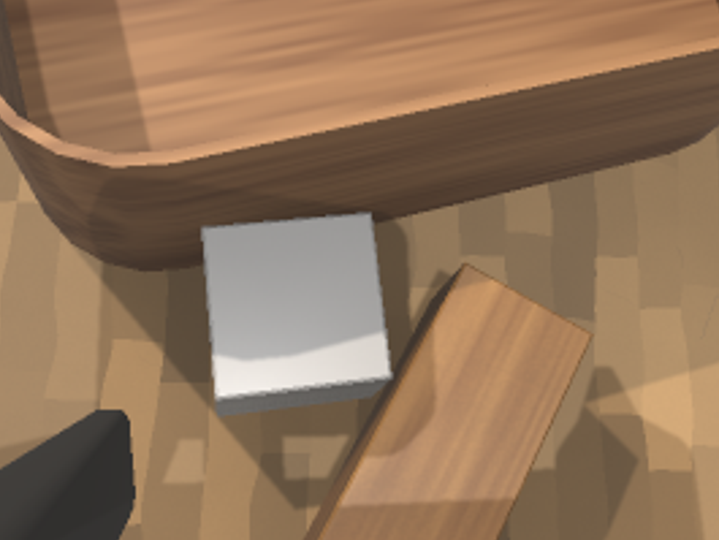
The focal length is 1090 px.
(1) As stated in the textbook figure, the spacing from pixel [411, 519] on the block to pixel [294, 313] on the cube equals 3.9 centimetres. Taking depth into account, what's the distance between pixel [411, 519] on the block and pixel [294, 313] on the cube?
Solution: It comes to 3.9 centimetres.
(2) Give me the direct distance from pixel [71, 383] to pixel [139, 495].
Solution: It comes to 2.4 centimetres.
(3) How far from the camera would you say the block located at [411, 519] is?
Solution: That's 17.9 centimetres.
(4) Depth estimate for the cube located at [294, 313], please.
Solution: 18.9 centimetres.
